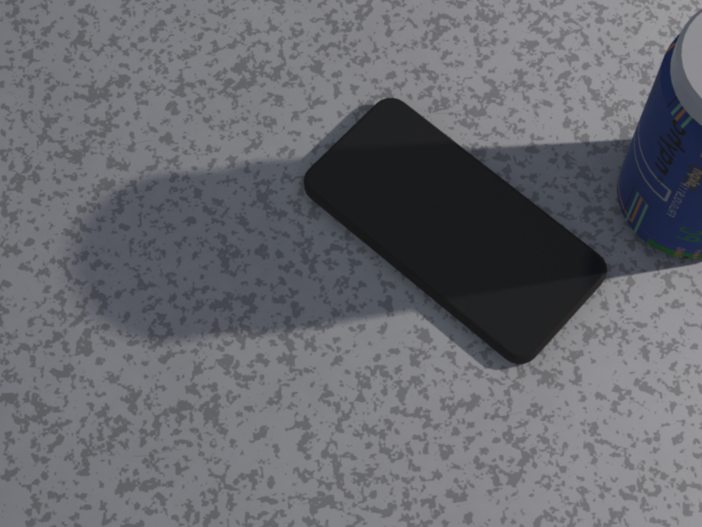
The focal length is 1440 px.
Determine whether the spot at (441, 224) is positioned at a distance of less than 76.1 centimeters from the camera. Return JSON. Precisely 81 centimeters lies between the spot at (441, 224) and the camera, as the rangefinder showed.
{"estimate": false}
